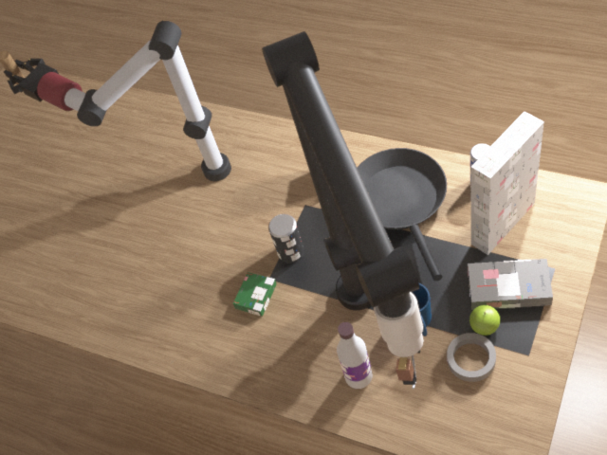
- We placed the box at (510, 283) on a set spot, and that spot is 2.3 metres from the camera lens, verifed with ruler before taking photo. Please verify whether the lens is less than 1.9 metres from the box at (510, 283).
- No.
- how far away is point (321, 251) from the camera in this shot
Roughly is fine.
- About 2.5 metres.
